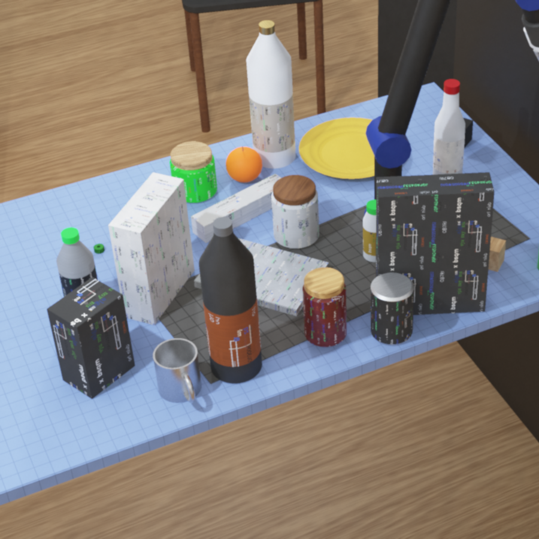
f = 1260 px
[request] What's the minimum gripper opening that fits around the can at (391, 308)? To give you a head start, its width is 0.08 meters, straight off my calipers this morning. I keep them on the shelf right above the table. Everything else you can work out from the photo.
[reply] 0.08 meters
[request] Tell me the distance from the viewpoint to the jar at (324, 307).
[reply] About 2.37 meters
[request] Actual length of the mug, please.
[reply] About 0.12 meters
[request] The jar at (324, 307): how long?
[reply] About 0.16 meters
